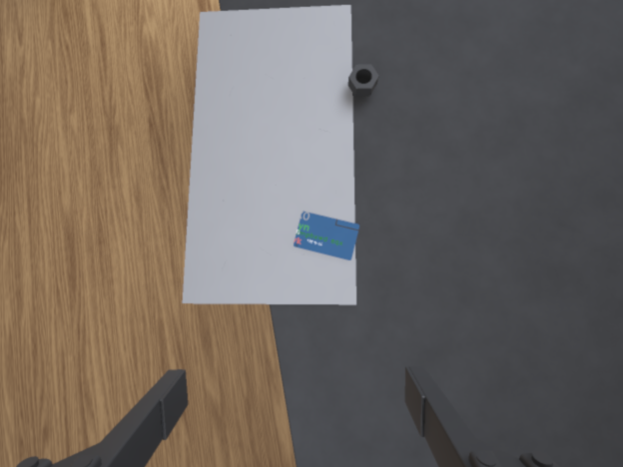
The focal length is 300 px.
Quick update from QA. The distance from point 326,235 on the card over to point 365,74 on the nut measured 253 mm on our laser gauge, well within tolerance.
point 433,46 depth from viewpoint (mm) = 466
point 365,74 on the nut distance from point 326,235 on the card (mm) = 253
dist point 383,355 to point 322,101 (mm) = 382
